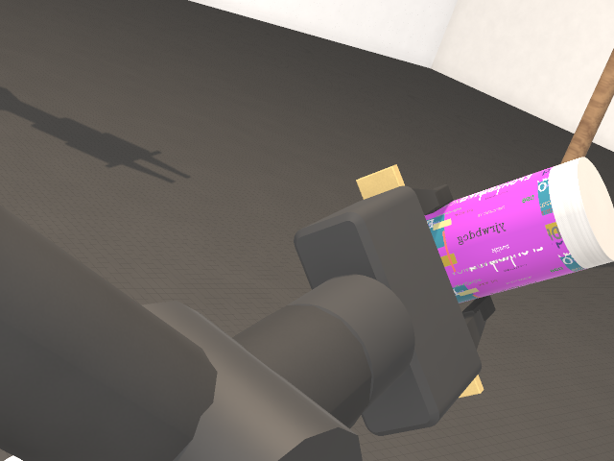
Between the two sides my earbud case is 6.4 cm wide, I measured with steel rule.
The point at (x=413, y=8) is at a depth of 409.2 cm.
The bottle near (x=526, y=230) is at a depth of 43.1 cm.
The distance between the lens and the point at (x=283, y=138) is 159.6 cm.
